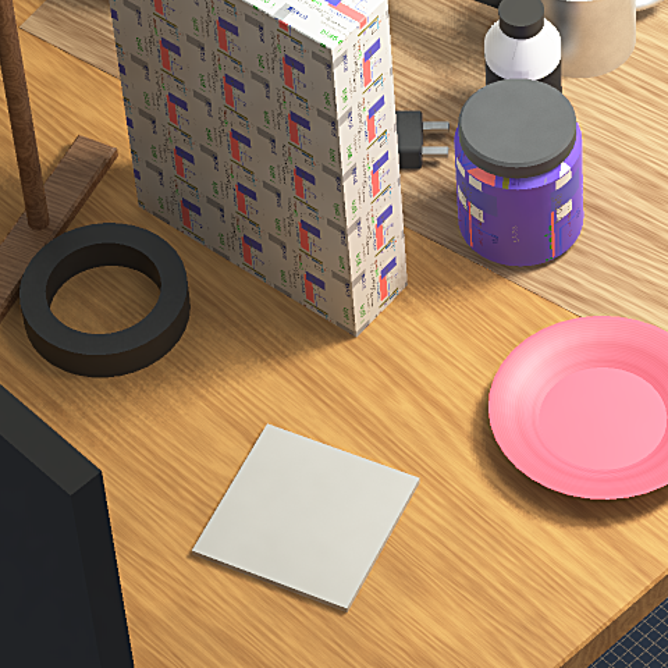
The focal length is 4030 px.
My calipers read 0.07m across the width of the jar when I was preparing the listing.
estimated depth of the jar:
2.24m
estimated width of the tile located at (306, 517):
0.09m
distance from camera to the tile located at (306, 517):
2.19m
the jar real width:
0.07m
